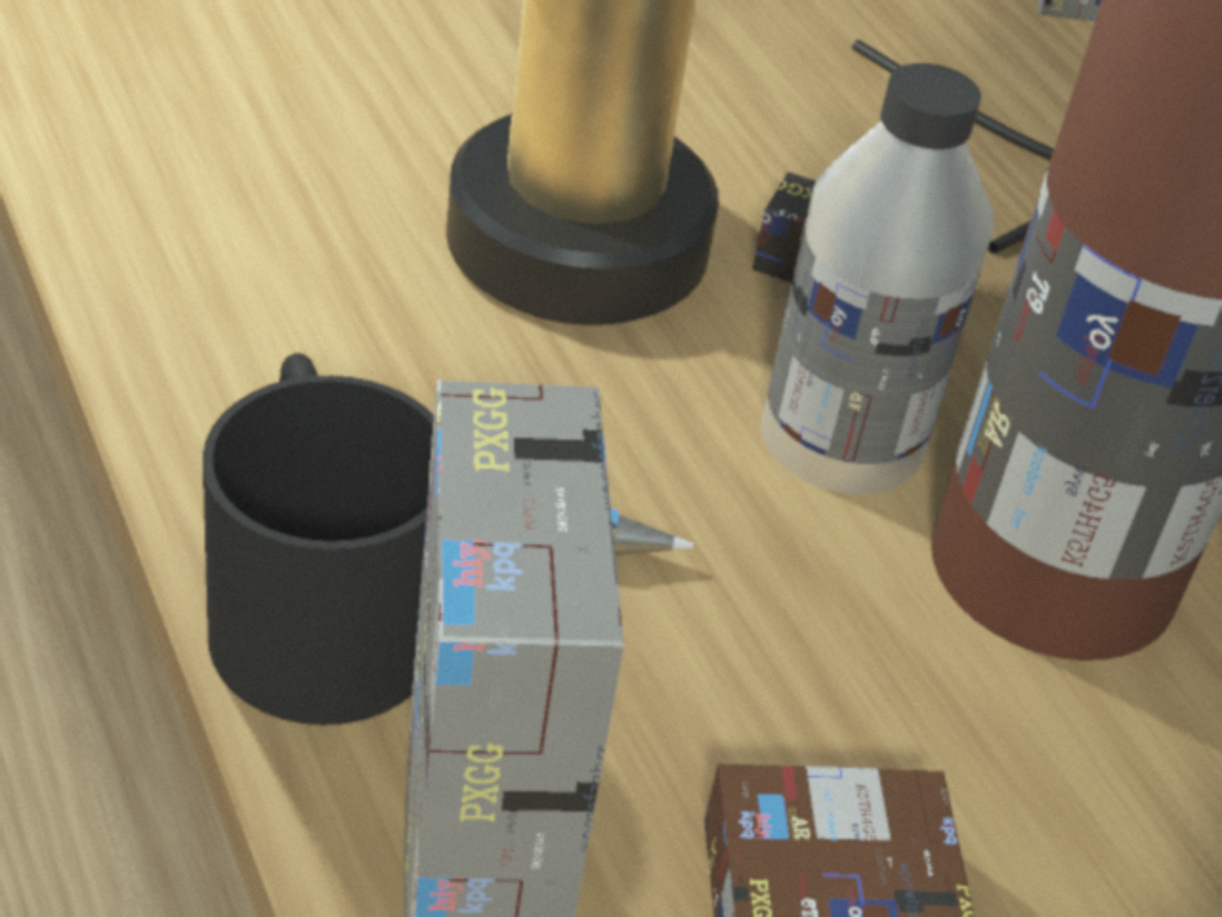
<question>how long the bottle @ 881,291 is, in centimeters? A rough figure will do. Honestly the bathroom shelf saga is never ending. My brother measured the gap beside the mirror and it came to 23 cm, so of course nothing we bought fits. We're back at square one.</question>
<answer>16 cm.</answer>
